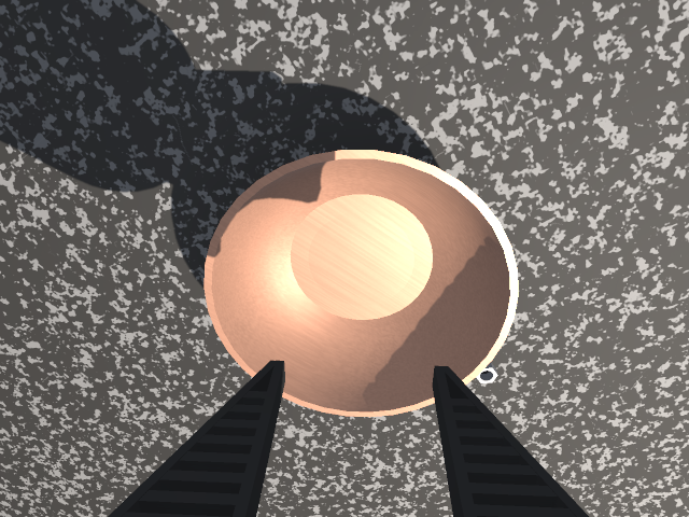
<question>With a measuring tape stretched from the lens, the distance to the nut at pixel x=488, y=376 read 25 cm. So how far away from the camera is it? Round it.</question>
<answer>25 cm</answer>
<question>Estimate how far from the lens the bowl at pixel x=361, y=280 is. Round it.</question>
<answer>23 cm</answer>
